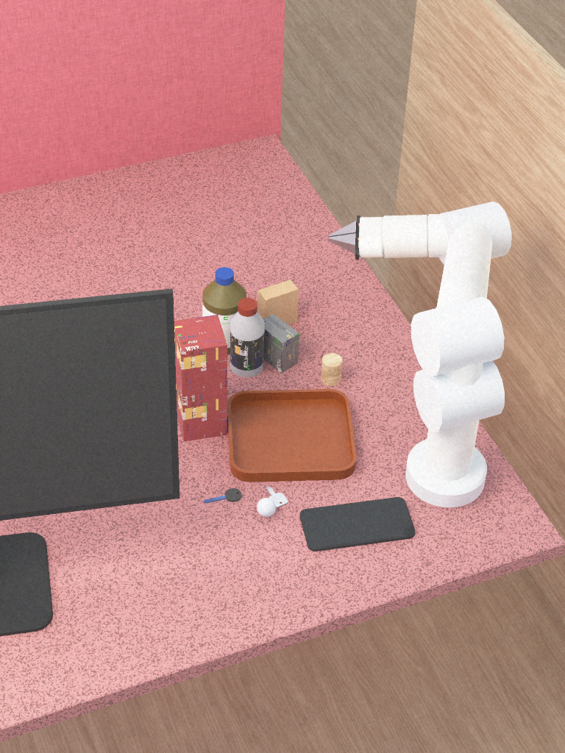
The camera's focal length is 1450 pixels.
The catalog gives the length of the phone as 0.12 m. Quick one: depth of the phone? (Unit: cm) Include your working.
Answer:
Physical size = 12.0 cm (from the question)
Opposite edges: (304, 531), (409, 517)
Size in pixels = √((409 - 304)² + (531 - 517)²) = 106 px
Distance = focal length · physical size / size in pixels = 1450 · 12.0 / 106 = 164.2 cm
